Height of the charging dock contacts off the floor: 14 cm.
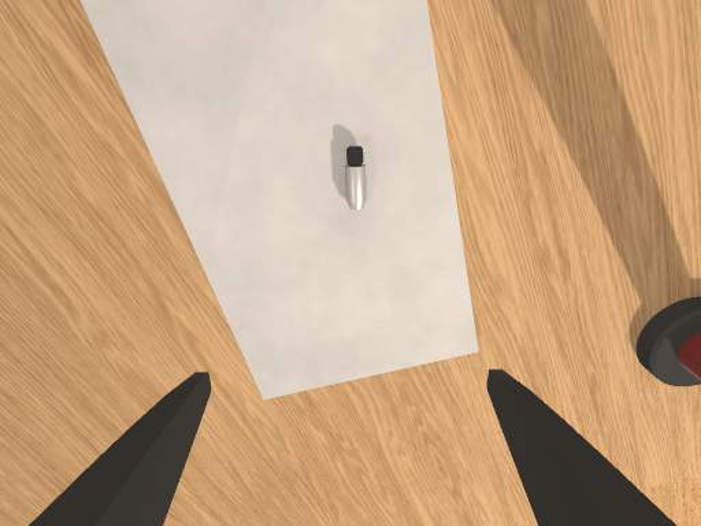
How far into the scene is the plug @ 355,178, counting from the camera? Around 27.8 cm.
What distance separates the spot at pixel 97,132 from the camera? Around 27.6 cm.
